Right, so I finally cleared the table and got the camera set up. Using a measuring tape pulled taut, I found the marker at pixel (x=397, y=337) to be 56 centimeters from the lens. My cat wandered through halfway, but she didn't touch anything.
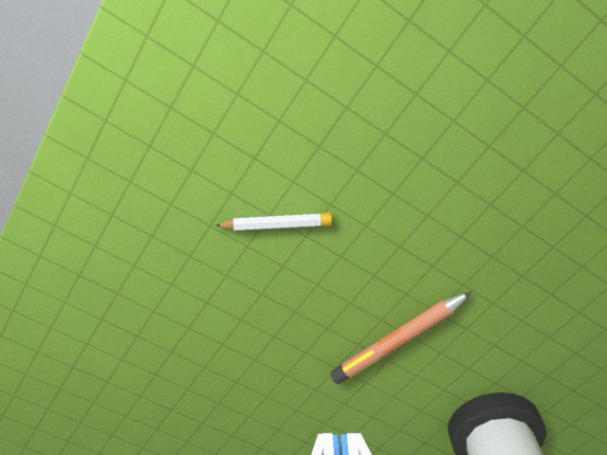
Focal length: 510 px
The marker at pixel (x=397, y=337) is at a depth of 56 centimeters.
